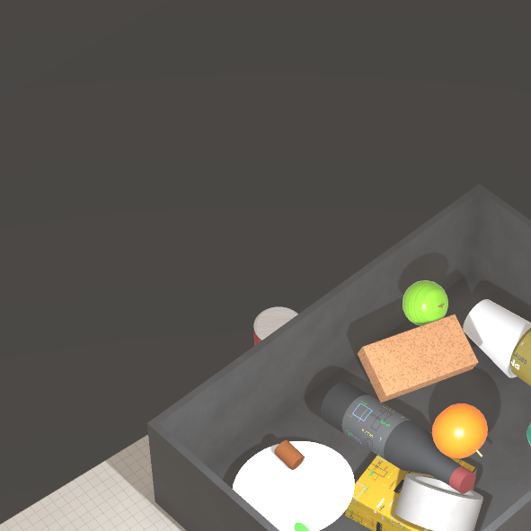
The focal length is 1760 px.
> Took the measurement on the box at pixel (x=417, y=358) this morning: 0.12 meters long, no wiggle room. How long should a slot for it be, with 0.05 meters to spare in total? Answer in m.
0.17 meters
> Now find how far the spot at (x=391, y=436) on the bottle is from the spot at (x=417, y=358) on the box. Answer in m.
0.1 meters
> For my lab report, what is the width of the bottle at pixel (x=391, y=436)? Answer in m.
0.05 meters
